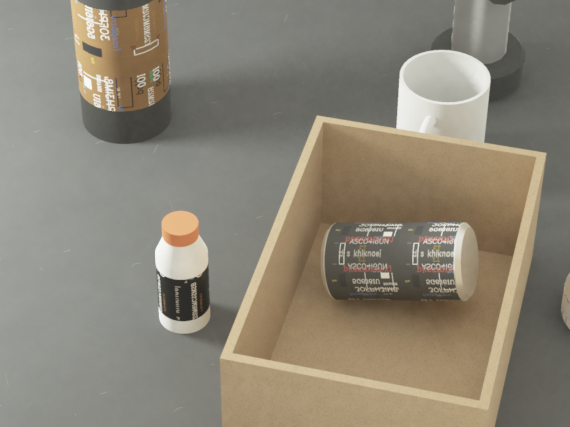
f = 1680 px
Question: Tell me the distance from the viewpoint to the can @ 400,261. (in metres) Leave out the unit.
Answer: 1.39

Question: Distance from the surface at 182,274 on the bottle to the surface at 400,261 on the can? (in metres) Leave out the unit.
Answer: 0.18

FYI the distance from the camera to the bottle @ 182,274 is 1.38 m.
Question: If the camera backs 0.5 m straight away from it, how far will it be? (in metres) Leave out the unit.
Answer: 1.88

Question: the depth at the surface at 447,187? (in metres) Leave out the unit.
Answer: 1.46

